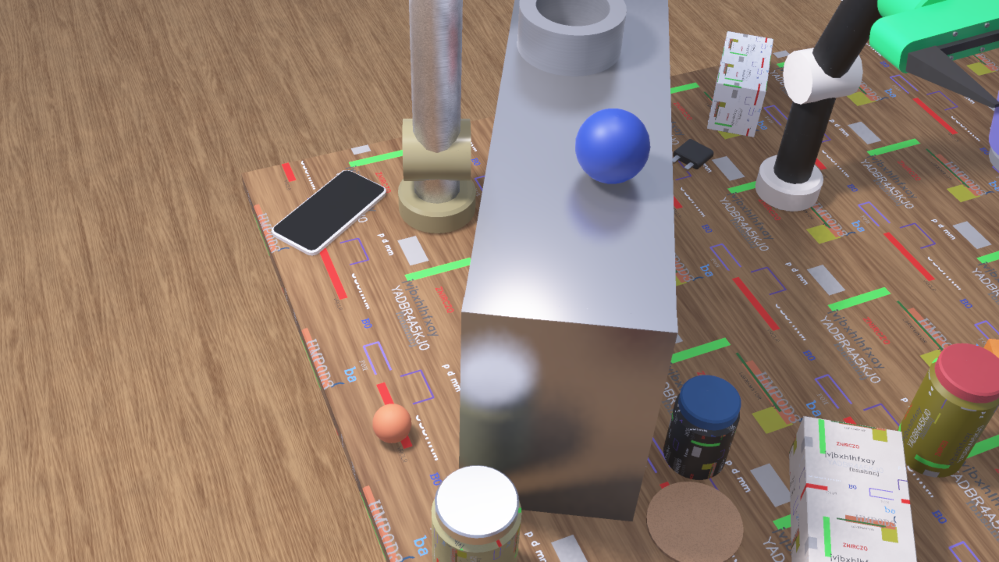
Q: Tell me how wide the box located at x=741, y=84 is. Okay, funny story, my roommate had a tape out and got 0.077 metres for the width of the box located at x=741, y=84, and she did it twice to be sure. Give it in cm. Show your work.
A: True size = 7.7 cm (given)
There's nothing to calculate: the width is 7.7 cm.
